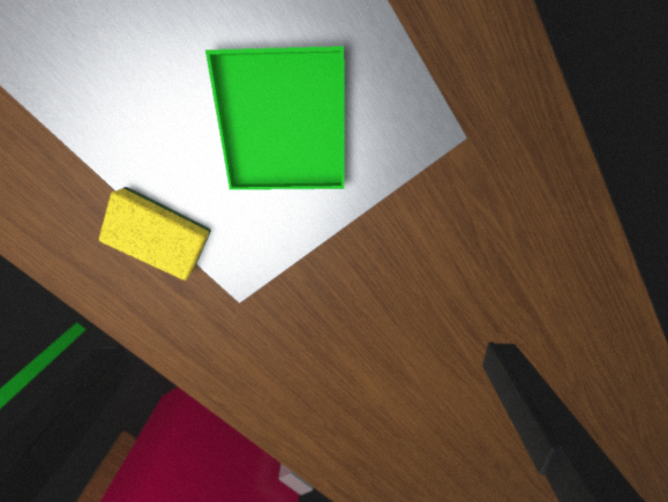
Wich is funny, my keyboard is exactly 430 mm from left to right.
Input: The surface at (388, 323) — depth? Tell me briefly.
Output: Approximately 440 mm.
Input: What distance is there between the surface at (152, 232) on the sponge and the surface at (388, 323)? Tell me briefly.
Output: The distance is about 313 mm.
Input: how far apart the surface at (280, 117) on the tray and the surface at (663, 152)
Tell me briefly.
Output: It comes to 1559 mm.
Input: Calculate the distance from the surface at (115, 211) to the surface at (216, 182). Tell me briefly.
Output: Just about 111 mm.
